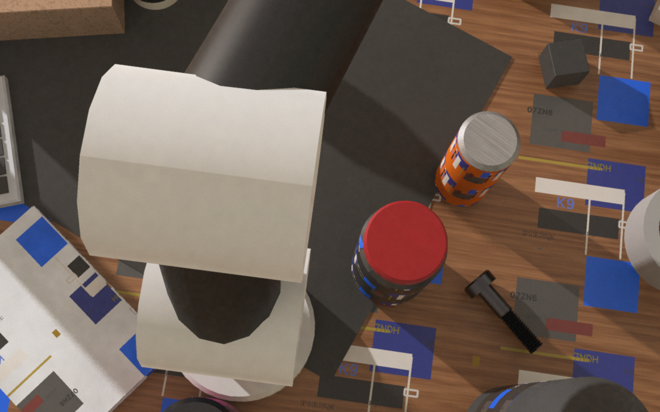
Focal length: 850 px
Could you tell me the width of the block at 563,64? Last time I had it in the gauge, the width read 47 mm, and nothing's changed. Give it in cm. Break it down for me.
Physical size ≈ 4.7 cm (from the question)
So the width is 4.7 cm.
